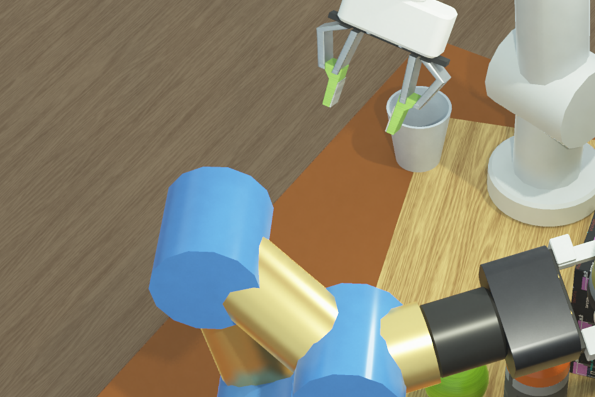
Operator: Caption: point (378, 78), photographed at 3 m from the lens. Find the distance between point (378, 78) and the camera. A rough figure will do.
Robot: 3 m.
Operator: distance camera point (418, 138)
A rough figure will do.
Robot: About 1.7 m.
